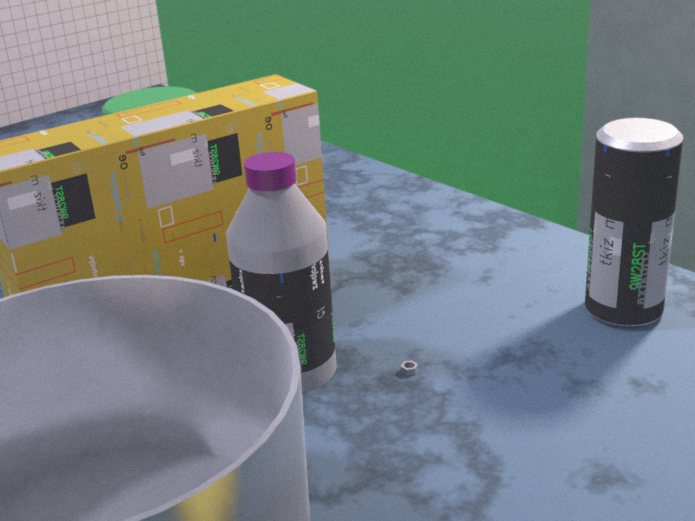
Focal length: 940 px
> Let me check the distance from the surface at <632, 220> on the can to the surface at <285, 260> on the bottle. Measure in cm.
22.5
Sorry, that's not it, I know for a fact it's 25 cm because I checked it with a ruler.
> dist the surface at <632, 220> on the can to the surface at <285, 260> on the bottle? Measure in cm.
25
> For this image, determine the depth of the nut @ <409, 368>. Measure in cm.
68
